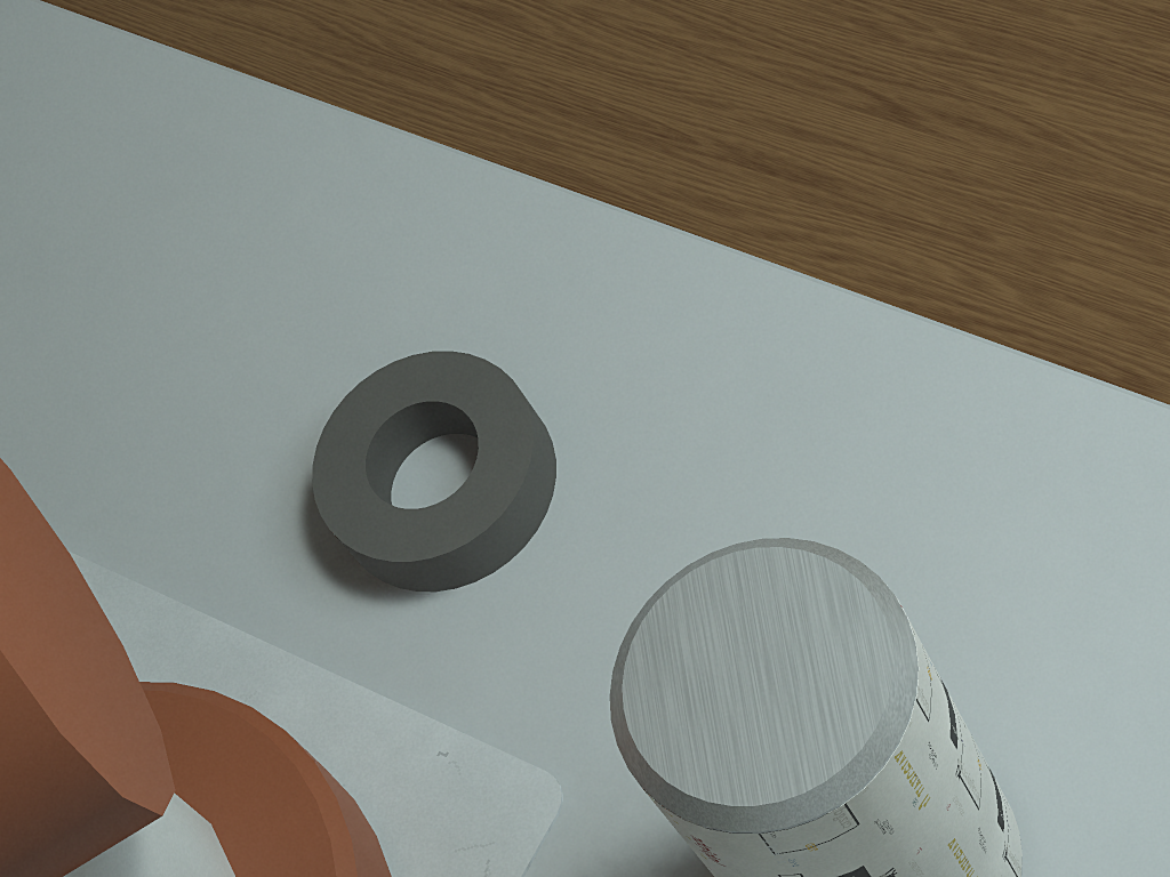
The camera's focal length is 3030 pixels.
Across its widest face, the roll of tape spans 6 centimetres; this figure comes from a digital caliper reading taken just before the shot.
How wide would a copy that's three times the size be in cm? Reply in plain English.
It works out to 18cm.
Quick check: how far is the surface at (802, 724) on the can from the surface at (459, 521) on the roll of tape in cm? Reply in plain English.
The segment joining the surface at (802, 724) on the can and the surface at (459, 521) on the roll of tape has a length of 18.8cm.
